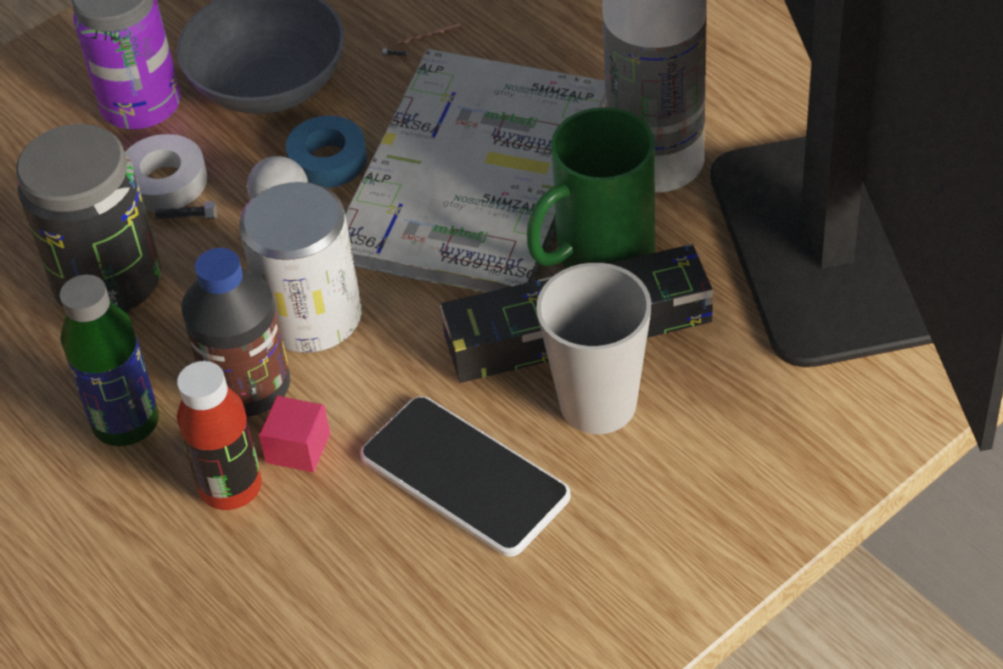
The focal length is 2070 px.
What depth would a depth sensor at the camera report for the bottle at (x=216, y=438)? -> 1.36 m
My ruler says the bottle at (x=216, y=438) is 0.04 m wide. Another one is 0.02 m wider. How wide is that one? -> 0.06 m
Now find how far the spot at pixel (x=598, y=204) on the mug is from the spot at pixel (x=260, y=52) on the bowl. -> 0.36 m
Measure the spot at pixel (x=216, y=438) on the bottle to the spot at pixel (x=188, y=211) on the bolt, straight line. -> 0.27 m
